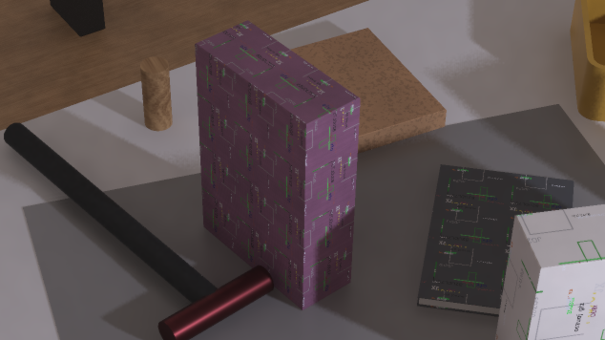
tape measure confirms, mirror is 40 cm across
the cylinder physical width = 3 cm.
